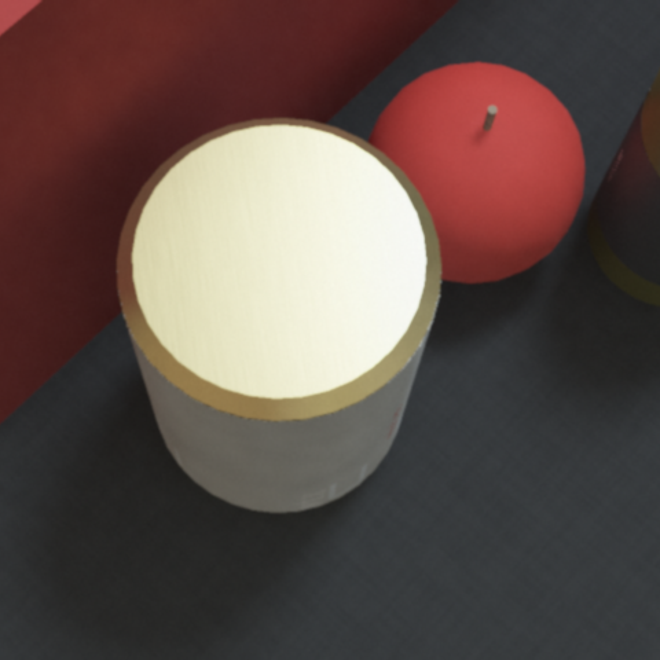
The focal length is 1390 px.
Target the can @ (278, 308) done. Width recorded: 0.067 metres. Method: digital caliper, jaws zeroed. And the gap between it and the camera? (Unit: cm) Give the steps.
Physical size = 6.7 cm (given)
Opposite edges: (117, 263), (420, 359)
Size in the image = √((420 - 117)² + (359 - 263)²) = 318 px
Depth = focal length × physical size / size in the image = 1390 × 6.7 / 318 = 29.3 cm
